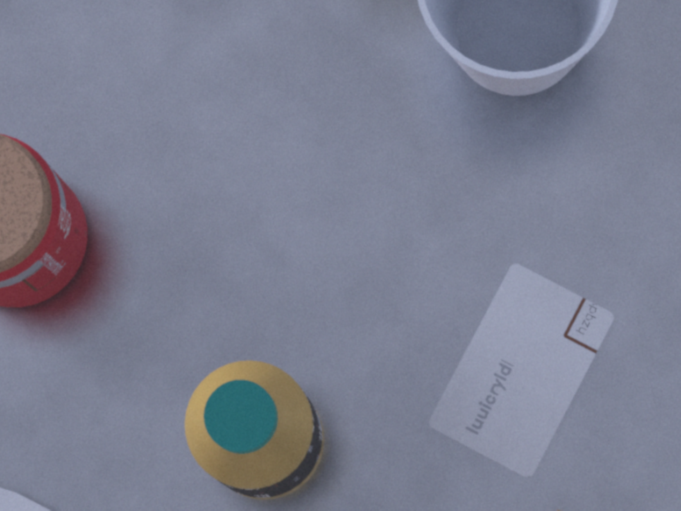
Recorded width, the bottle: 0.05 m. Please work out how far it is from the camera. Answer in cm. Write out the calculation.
True size ≈ 5.0 cm (from the question)
Opposite edges: (211, 474), (299, 386)
Size in pixels = √((299 − 211)² + (474 − 386)²) = 124 px
Focal length ≈ 2890 px
Distance from the camera = focal length × true size / size in pixels = 2890 × 5.0 / 124 = 116.5 cm
